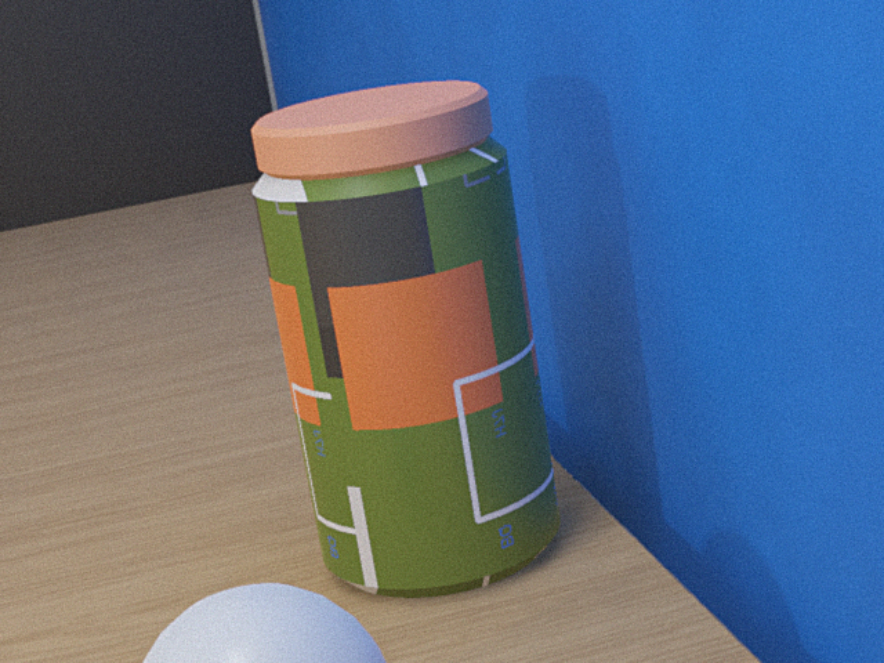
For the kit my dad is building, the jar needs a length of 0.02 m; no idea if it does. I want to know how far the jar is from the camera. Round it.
0.46 m.
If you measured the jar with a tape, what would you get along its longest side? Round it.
0.16 m.
